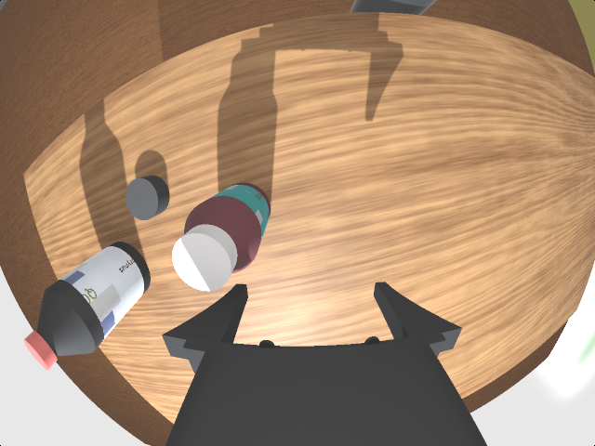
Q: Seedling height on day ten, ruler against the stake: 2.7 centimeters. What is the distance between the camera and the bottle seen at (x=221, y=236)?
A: 10.2 centimeters
